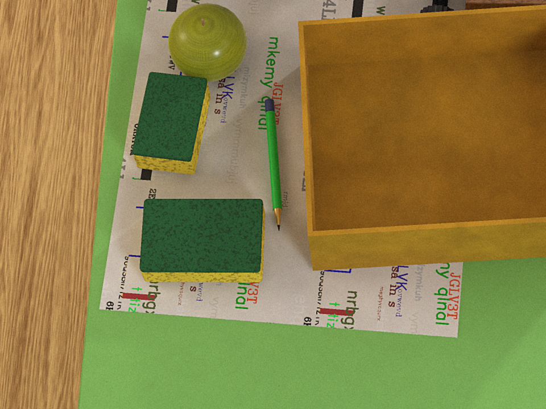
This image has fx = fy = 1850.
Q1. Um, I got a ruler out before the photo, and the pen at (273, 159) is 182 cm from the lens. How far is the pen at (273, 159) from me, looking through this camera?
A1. Depth: 182 cm.

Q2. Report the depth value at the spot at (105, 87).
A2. The depth is 274 cm.

